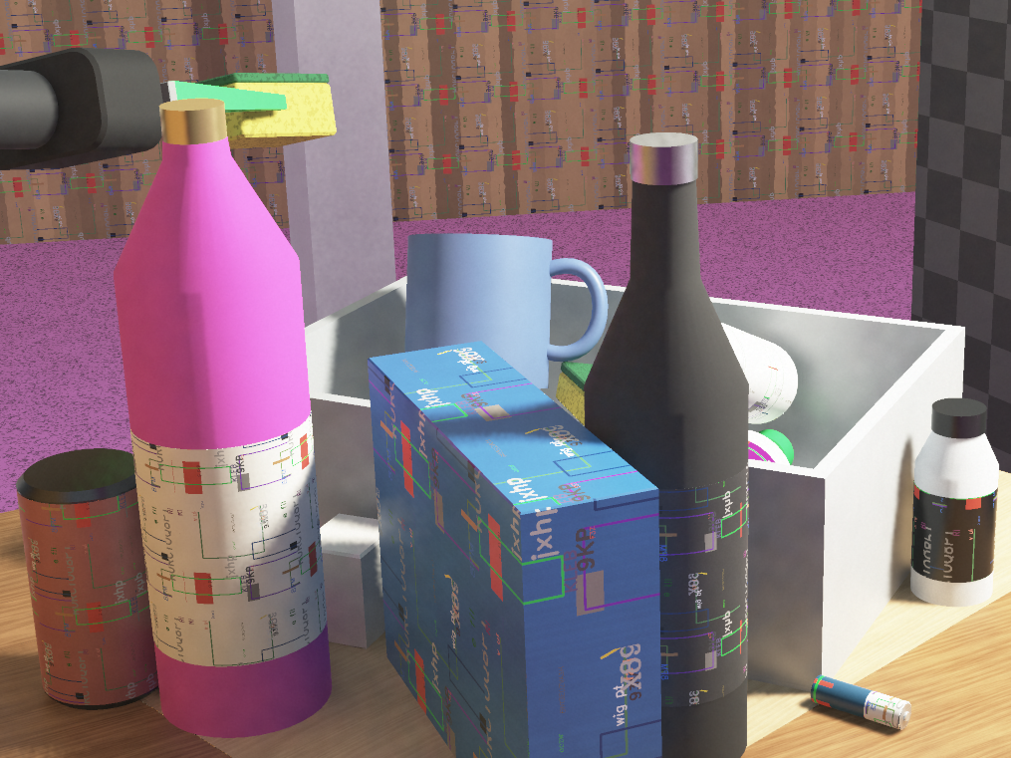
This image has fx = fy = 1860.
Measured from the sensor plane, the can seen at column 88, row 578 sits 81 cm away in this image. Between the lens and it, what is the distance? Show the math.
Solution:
Distance ≈ 81.0 cm (from the question)
There's nothing to calculate: the depth is 81.0 cm.
